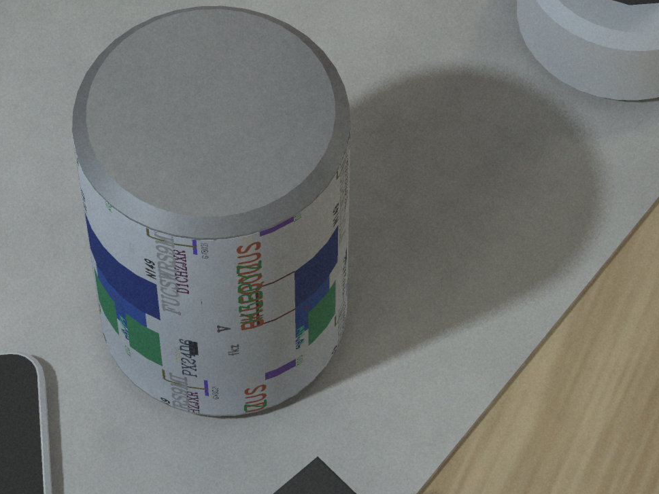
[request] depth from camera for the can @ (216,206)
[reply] Around 65.8 cm
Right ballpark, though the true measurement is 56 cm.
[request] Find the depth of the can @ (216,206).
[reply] 56 cm
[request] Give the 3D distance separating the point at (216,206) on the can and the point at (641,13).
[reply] Around 15.9 cm
